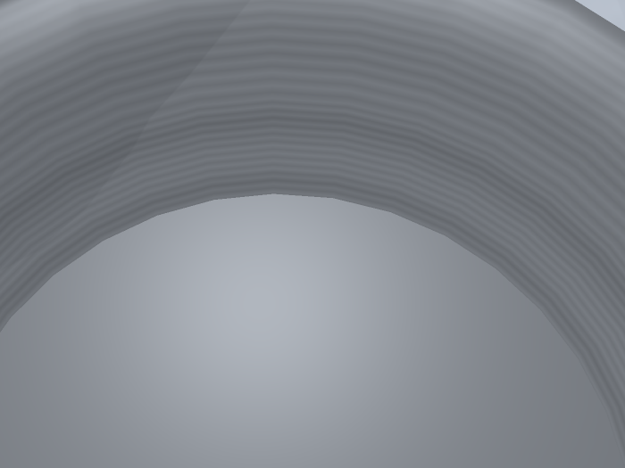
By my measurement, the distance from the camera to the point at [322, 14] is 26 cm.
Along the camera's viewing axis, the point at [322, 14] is 26 cm out.
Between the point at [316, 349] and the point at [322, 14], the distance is 4.4 cm.
